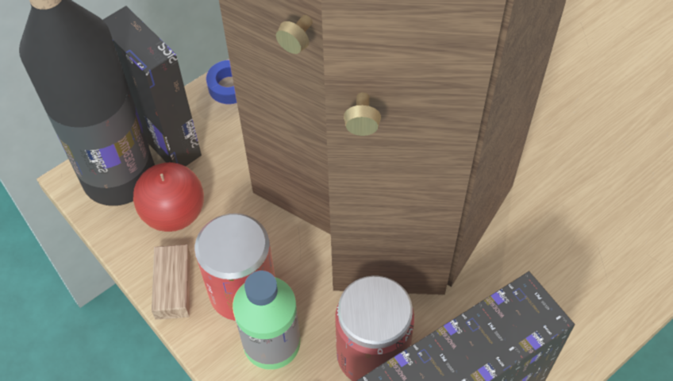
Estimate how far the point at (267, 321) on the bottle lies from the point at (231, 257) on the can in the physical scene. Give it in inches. 3 inches.
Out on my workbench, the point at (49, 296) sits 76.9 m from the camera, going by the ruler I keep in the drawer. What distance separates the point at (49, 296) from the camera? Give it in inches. About 76.9 inches, going by the photo. Is 76.9 m a typo?
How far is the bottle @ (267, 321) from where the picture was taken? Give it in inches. 33.2 inches.
